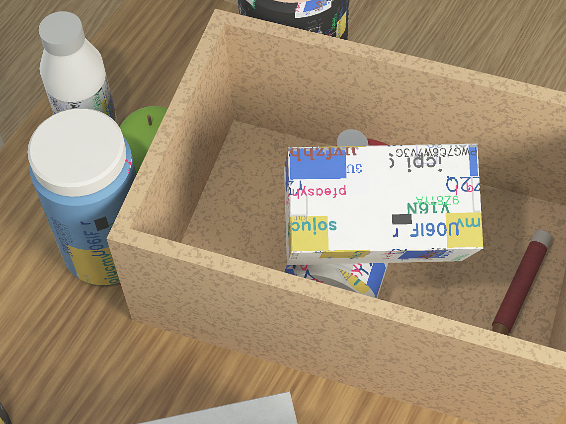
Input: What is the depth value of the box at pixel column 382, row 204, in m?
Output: It's about 0.672 meters away.
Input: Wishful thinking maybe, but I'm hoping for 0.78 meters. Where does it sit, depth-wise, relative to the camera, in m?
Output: Approximately 0.672 meters.
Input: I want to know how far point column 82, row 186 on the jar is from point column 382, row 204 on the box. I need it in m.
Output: It comes to 0.19 meters.
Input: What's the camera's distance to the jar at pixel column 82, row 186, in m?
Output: Roughly 0.691 meters from the viewpoint.
